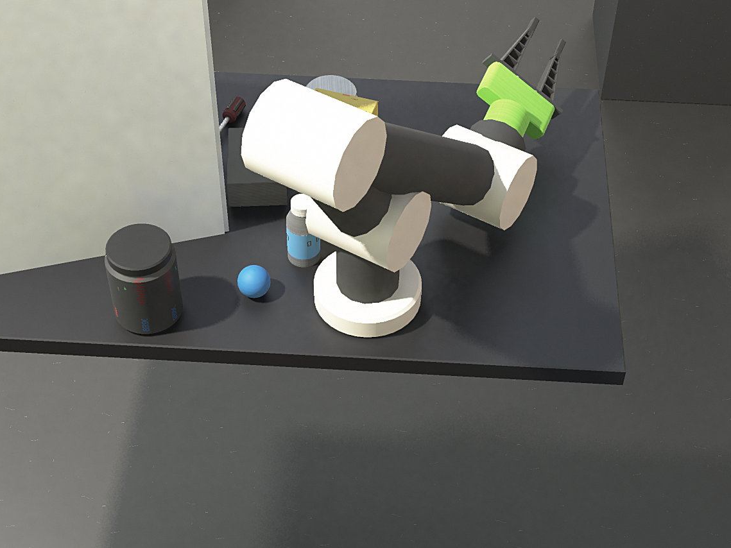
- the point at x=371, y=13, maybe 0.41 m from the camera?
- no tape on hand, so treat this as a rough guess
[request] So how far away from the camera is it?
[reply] That's 3.59 m.
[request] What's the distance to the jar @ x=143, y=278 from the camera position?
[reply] It's 1.59 m away.
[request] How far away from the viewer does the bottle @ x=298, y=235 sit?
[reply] Looks like 1.71 m.
